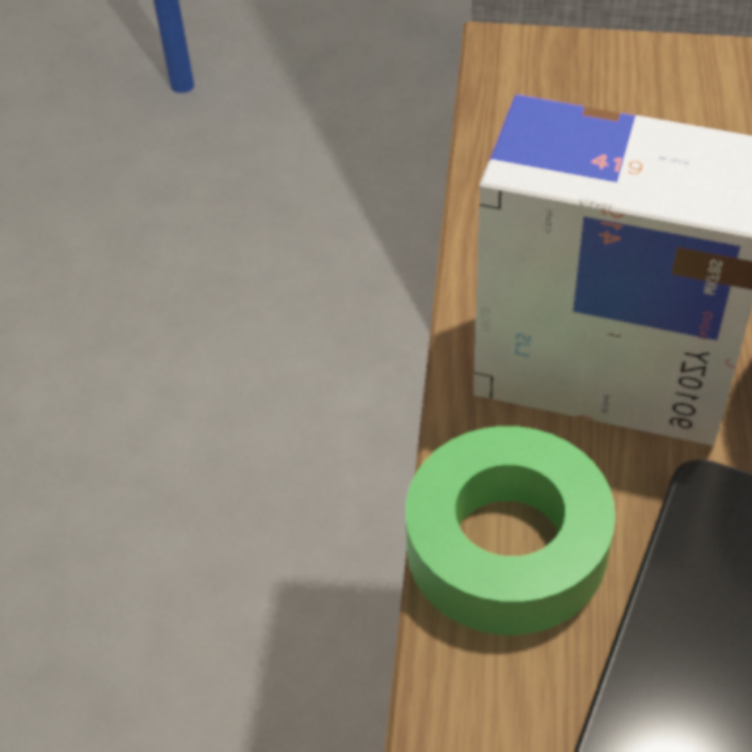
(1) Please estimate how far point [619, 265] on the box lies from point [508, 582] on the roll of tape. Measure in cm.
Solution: 9.4cm
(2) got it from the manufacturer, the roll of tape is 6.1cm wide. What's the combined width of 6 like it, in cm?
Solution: 36.6cm
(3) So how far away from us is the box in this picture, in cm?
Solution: 36.7cm
